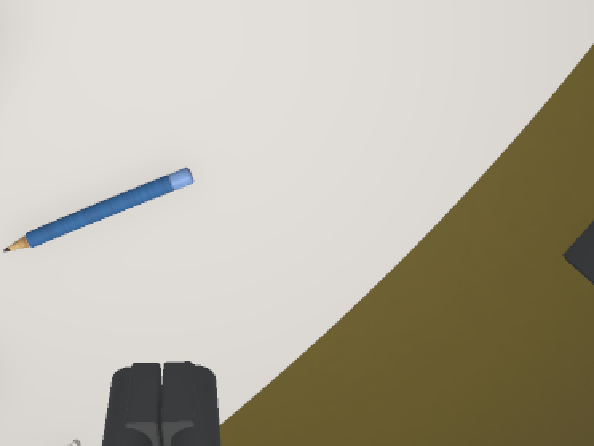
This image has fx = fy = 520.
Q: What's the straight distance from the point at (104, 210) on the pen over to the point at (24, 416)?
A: 7.5 inches
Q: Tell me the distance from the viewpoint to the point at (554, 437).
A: 90.2 inches
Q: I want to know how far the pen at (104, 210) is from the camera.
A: 10.5 inches
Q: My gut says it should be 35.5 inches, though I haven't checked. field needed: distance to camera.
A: 10.5 inches
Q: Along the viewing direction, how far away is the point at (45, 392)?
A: 12.7 inches
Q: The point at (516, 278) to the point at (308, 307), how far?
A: 61.4 inches
